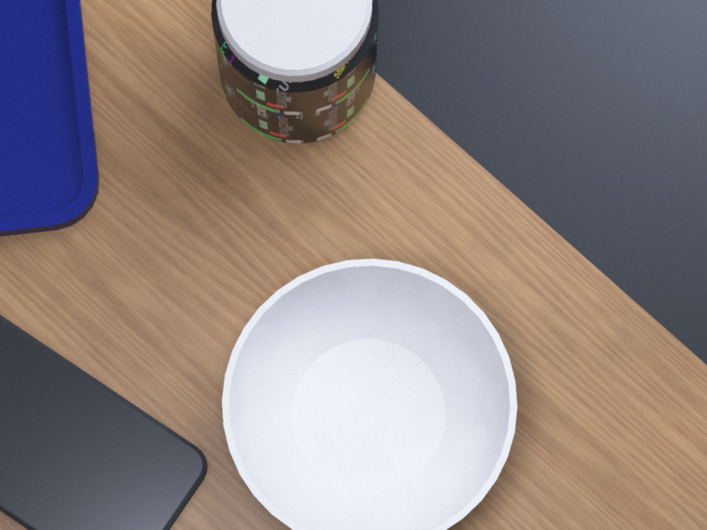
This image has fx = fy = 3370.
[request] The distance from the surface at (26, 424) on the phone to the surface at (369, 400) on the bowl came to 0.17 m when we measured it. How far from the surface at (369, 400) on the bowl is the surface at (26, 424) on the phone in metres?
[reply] 0.17 m
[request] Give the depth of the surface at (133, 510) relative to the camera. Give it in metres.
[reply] 1.65 m
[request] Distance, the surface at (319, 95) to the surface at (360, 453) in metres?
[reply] 0.19 m
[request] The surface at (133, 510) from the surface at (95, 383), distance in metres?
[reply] 0.07 m
